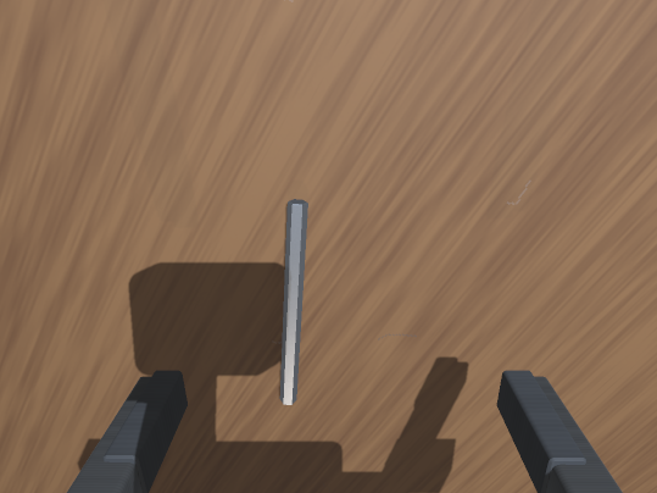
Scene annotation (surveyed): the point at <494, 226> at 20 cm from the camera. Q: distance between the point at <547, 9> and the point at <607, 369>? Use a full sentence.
From the point at <547, 9> to the point at <607, 369> it is 18 cm.
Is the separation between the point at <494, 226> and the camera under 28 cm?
yes
